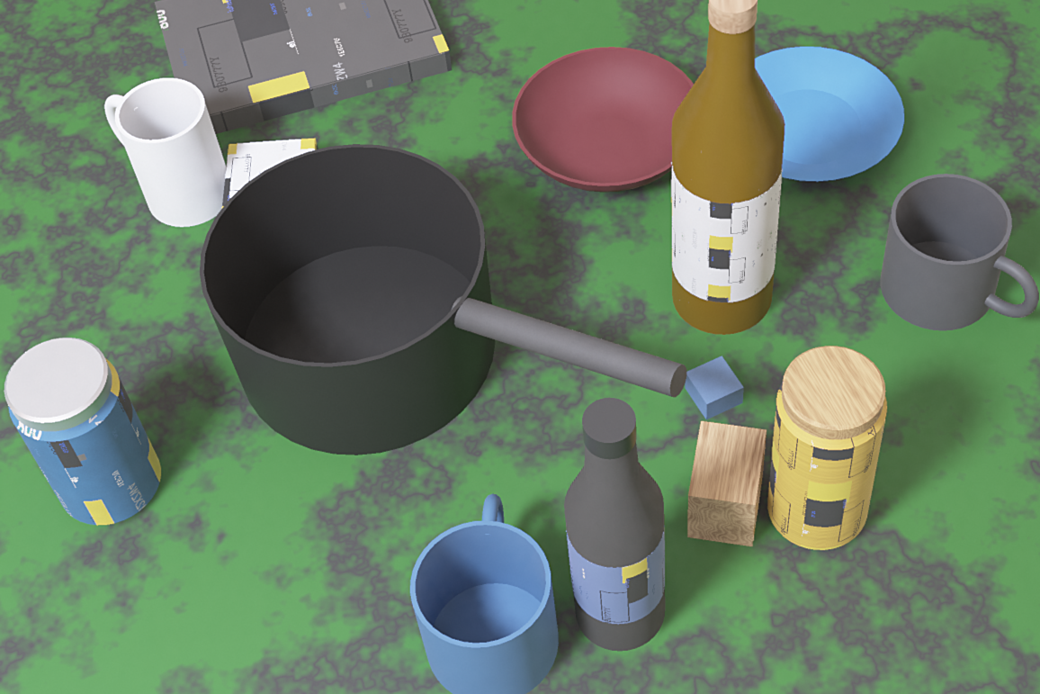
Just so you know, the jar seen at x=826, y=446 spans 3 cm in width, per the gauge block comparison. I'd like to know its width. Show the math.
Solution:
Real span ≈ 3.0 cm (your figure)
Answer: 3.0 cm
